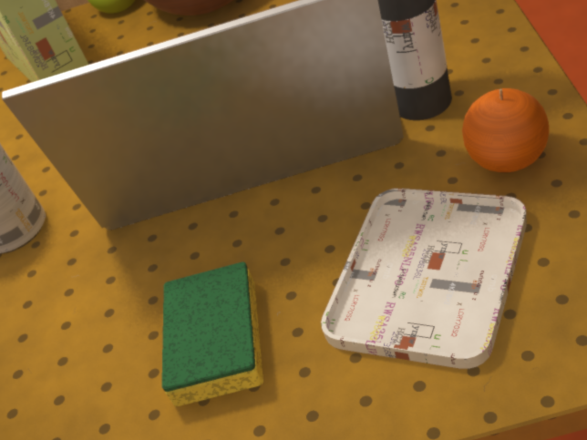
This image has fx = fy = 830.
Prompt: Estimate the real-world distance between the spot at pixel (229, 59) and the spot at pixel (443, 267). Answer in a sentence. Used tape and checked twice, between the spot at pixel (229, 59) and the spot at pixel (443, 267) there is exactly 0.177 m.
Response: Taking depth into account, the spot at pixel (229, 59) and the spot at pixel (443, 267) are 0.177 m apart.

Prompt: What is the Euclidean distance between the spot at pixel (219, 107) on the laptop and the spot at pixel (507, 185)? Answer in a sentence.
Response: The straight-line distance between the spot at pixel (219, 107) on the laptop and the spot at pixel (507, 185) is 0.19 m.

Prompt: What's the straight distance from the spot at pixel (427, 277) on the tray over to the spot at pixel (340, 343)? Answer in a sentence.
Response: Between the spot at pixel (427, 277) on the tray and the spot at pixel (340, 343), the distance is 0.068 m.

